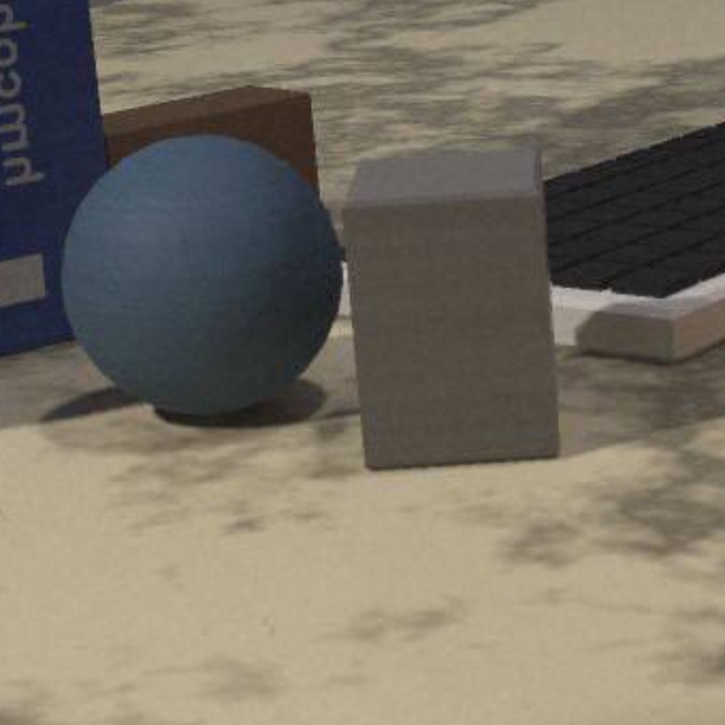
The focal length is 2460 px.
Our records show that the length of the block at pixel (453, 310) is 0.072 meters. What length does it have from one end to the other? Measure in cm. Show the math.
Real size = 7.2 cm (given)
Answer: 7.2 cm
